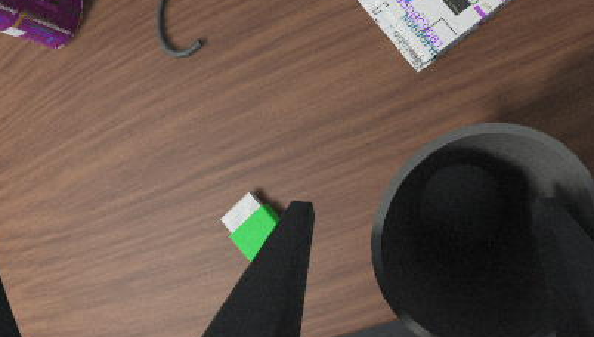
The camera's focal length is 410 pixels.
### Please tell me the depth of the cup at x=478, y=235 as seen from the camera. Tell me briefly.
203 millimeters or so.

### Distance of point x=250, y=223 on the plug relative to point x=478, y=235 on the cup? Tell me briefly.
Roughly 126 millimeters in a straight line.

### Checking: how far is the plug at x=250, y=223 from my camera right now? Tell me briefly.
About 235 millimeters.

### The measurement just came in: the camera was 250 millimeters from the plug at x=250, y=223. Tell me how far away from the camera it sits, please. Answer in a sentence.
That's 250 millimeters.

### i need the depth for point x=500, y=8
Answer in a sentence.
That's 209 millimeters.

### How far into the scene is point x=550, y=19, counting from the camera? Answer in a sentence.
That's 201 millimeters.

